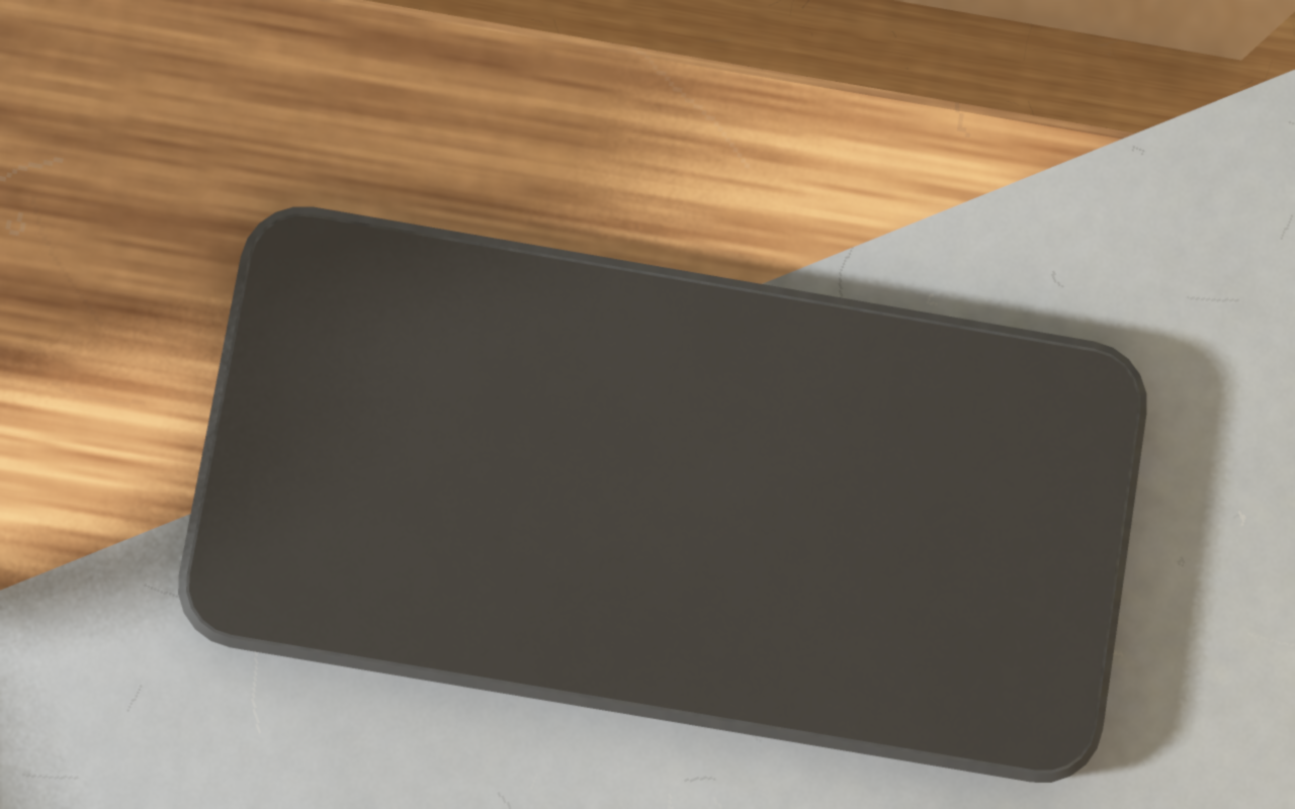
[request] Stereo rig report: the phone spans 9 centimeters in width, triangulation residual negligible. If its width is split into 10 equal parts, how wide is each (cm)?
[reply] 0.9 centimeters
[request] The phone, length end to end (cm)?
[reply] 18.6 centimeters
